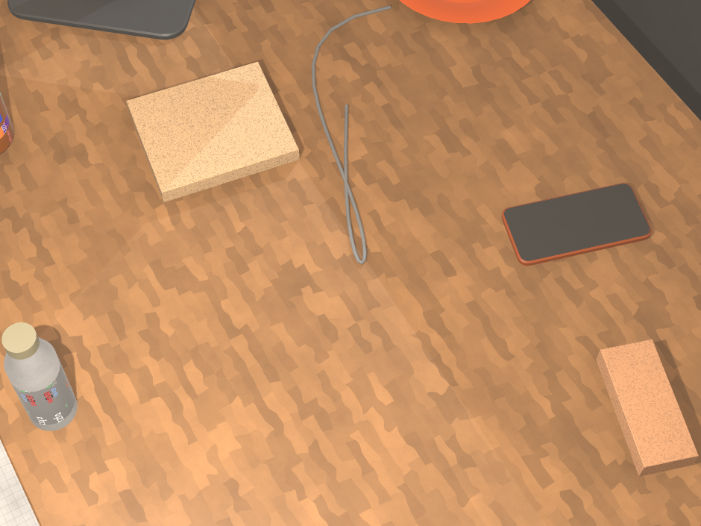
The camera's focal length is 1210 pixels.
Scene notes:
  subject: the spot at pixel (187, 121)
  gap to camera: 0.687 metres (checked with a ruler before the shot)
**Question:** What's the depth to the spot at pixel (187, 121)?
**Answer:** 0.687 metres

